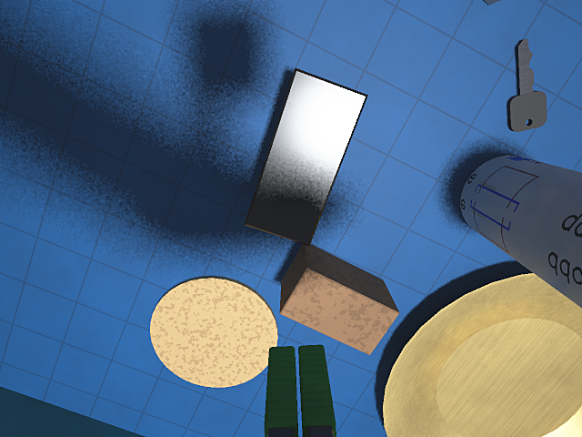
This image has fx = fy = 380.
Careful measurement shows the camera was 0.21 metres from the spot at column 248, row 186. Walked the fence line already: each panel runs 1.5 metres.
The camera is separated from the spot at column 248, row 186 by 0.21 metres.
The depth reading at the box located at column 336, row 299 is 0.189 metres.
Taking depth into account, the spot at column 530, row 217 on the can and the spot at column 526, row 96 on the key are 0.08 metres apart.
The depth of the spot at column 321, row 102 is 0.163 metres.
